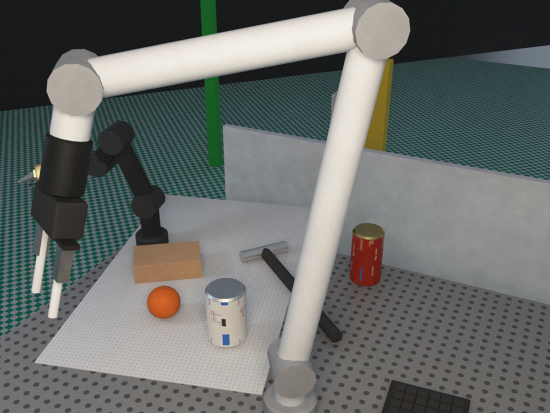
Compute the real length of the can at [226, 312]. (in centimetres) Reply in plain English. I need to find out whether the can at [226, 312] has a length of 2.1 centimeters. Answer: I'd put the can at [226, 312] at 12.6 centimeters.
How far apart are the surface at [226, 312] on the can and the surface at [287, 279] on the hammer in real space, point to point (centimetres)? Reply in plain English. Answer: 23 centimeters or so.
